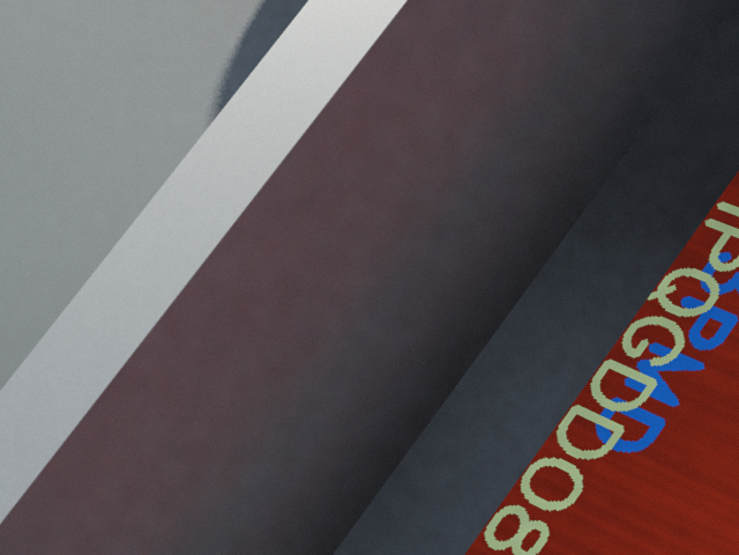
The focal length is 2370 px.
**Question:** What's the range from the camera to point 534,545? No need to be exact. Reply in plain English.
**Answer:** In camera coordinates, point 534,545 has a depth of 0.4 metres.

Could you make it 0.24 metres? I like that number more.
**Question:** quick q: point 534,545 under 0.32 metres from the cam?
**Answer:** no

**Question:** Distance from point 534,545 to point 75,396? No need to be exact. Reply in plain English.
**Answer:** Going straight from point 75,396 to point 534,545 covers 0.17 metres.

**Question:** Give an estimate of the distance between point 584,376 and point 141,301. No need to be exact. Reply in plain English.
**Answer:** Between point 584,376 and point 141,301, the distance is 0.23 metres.

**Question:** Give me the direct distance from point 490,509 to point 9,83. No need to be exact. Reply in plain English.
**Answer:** Between point 490,509 and point 9,83, the distance is 0.13 metres.

